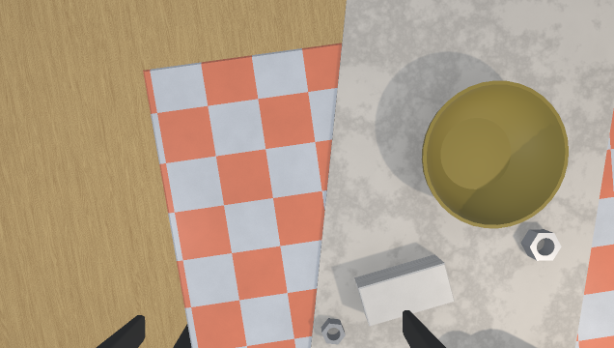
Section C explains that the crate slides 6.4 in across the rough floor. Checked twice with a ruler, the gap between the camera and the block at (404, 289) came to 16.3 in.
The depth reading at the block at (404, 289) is 16.3 in.
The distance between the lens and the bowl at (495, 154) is 16.8 in.
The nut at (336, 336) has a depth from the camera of 17.5 in.
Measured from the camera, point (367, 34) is 16.3 in away.
